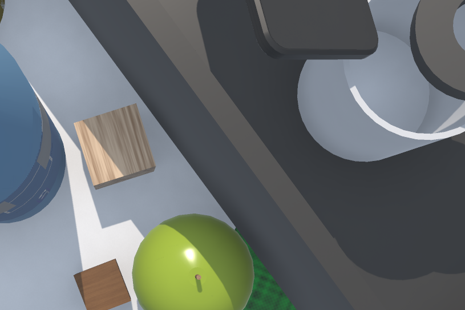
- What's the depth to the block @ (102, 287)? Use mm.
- 502 mm
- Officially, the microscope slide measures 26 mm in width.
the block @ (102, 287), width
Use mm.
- 26 mm
